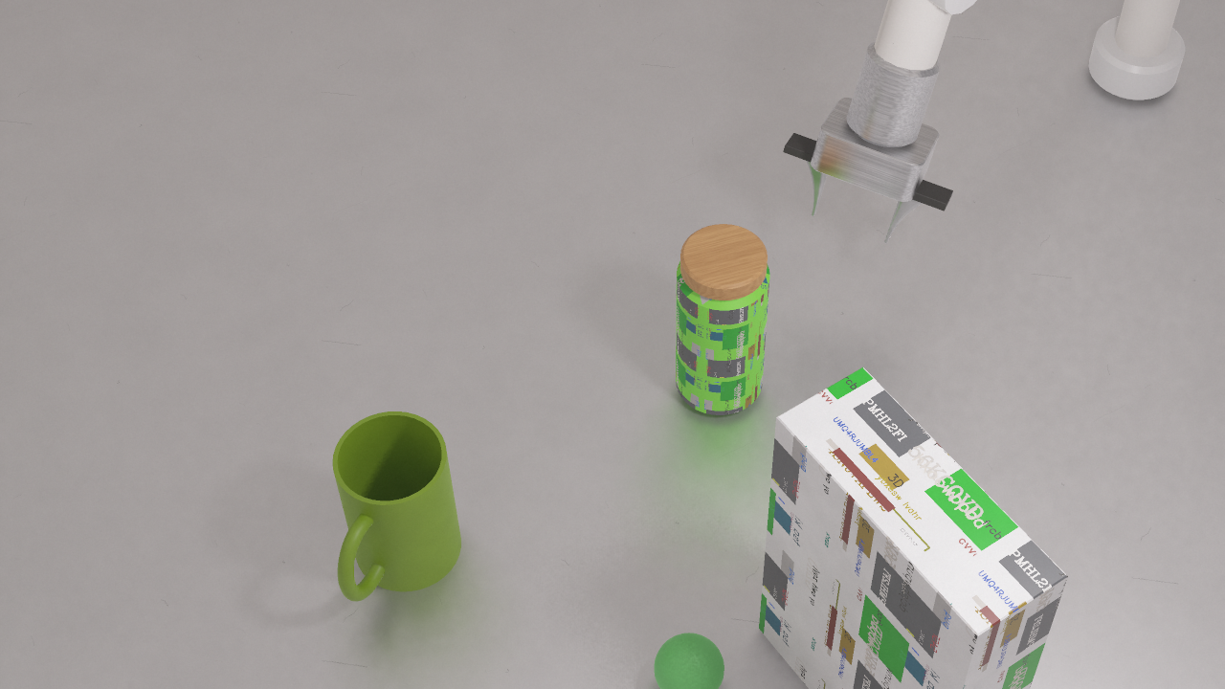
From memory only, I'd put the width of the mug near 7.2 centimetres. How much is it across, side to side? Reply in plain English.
I'd say 7 centimetres.
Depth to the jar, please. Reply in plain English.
The jar sits about 113.8 centimetres away.
